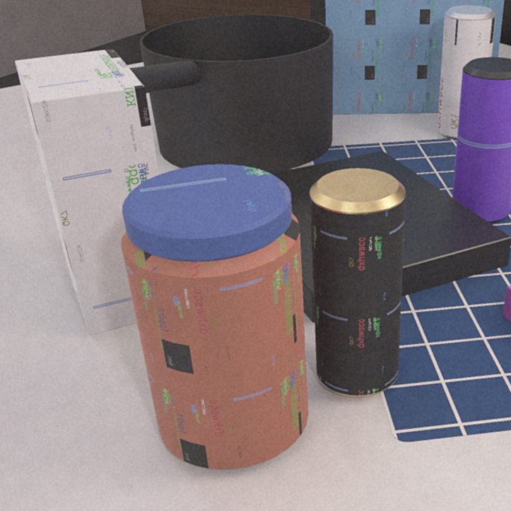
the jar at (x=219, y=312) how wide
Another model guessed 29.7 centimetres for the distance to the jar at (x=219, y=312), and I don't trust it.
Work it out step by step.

Distance from the camera ≈ 37.3 cm
Edges: (136, 321), (303, 312)
Span in pixels = √((303 - 136)² + (321 - 312)²) = 167 px
Focal length ≈ 730 px
True span = distance from the camera × span in pixels / focal length = 37.3 × 167 / 730 = 8.5 cm
